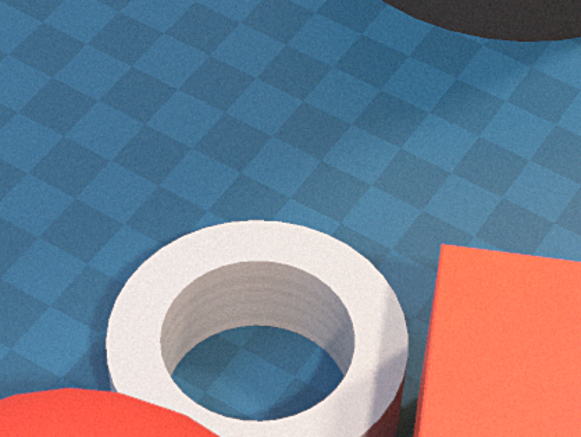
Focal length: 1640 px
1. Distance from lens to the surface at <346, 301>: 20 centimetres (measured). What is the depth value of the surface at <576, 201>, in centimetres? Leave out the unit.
22.9
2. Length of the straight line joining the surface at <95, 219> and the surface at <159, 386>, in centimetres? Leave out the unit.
4
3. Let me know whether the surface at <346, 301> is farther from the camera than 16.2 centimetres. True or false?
True.
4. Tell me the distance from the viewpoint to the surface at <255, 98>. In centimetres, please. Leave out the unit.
24
